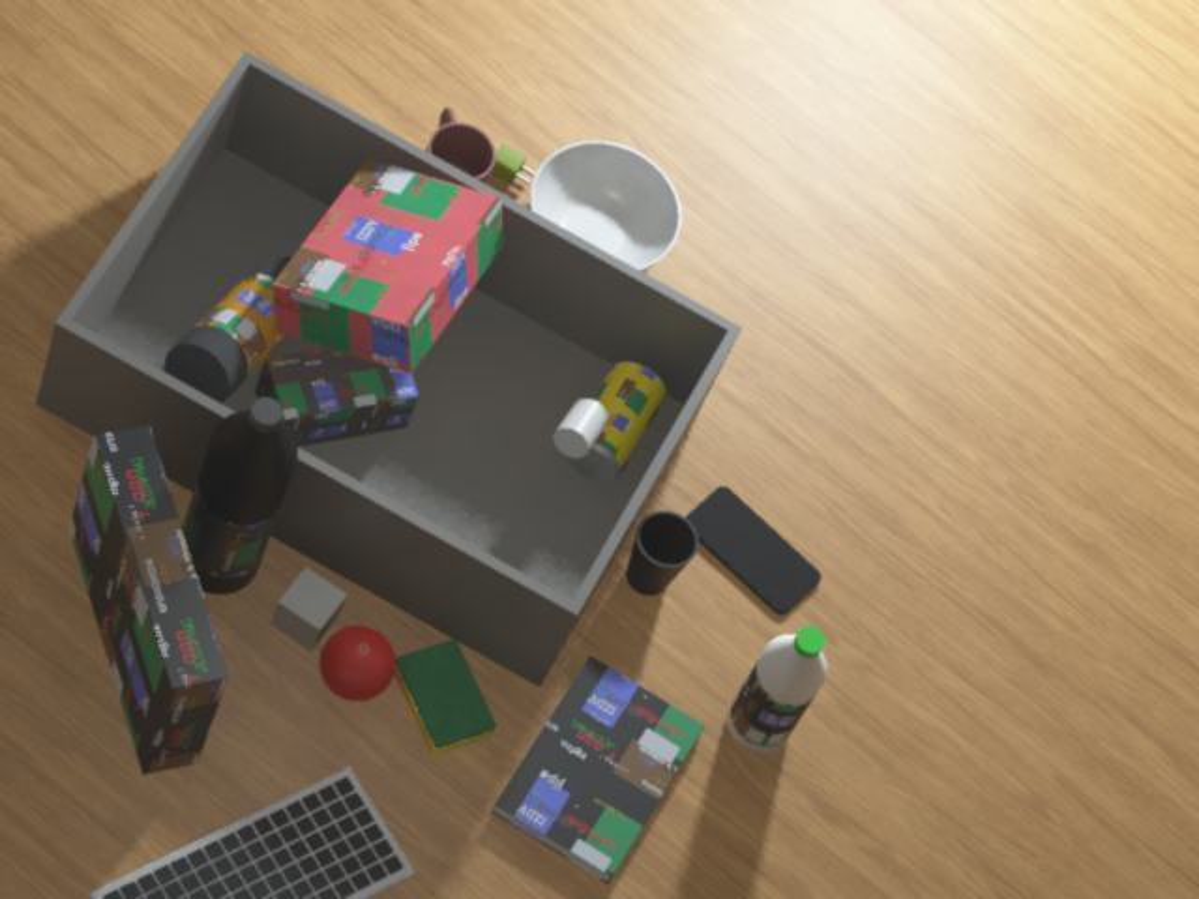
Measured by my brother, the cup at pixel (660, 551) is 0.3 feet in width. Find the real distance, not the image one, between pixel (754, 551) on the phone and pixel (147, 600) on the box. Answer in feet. 2.5
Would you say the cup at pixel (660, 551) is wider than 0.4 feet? no
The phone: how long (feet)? 0.5
